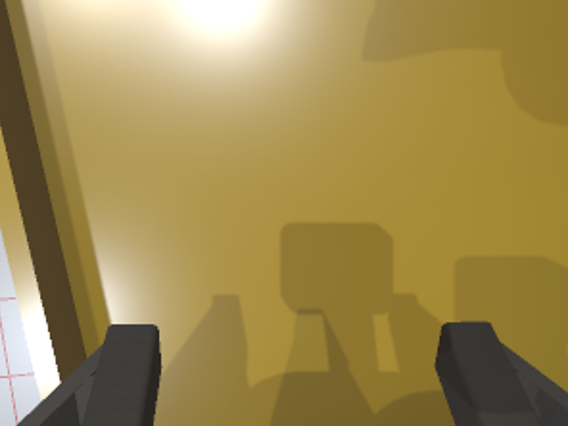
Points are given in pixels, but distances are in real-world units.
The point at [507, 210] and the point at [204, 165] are 10.9 centimetres apart.
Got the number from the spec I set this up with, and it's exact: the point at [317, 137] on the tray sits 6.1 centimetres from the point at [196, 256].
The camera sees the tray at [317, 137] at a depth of 23.4 centimetres.
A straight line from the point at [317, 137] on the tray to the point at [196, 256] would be 6.1 centimetres long.
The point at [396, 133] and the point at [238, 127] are 5.5 centimetres apart.
